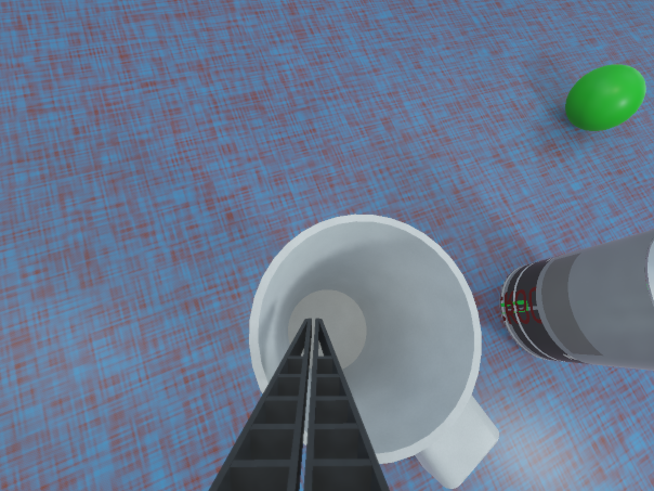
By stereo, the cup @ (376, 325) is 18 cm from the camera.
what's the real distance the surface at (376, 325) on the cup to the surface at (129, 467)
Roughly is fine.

~15 cm

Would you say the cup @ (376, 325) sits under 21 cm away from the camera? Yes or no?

yes

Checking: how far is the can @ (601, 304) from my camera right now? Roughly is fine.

~14 cm

